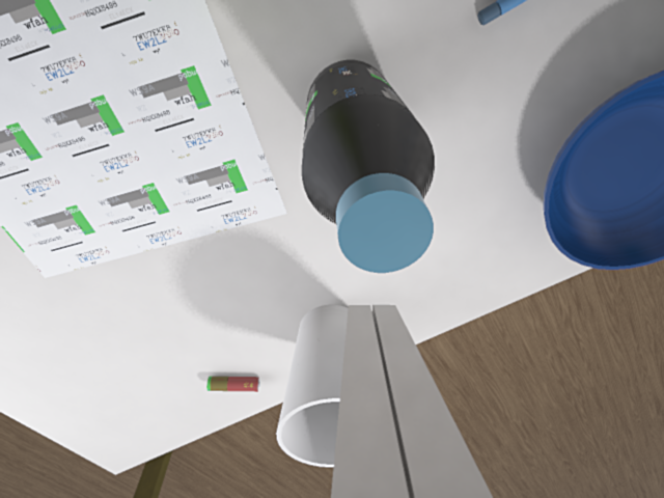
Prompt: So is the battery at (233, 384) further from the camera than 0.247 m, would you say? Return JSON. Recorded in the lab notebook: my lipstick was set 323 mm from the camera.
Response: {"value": true}

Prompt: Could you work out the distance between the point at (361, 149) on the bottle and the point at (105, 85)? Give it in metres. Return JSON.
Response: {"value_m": 0.2}

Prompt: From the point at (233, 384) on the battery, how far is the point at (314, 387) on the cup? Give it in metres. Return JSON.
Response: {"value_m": 0.152}

